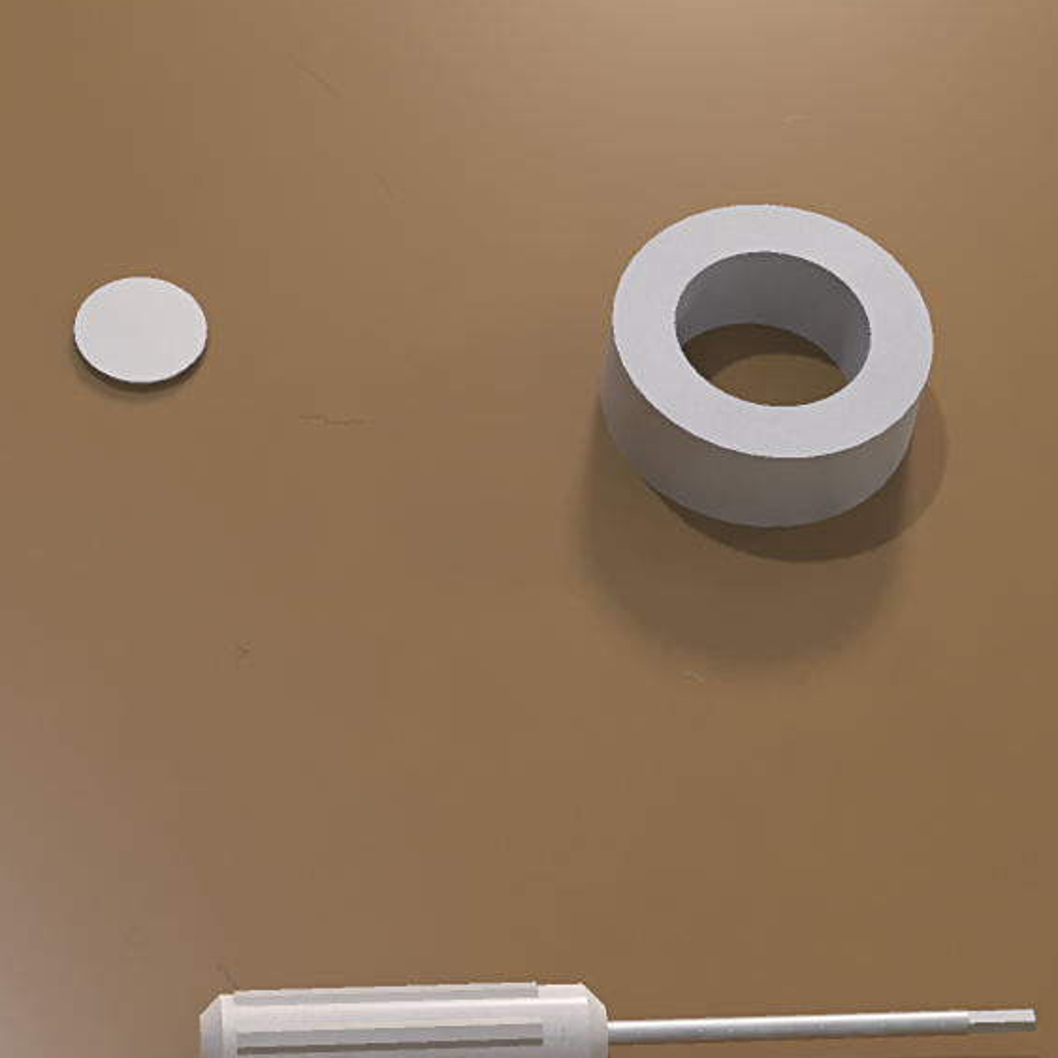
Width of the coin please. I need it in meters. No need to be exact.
~0.02 meters
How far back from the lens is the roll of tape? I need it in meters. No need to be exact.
~0.65 meters
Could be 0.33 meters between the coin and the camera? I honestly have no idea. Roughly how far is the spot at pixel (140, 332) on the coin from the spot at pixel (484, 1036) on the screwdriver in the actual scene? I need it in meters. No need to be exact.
~0.15 meters
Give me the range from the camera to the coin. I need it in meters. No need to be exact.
~0.65 meters
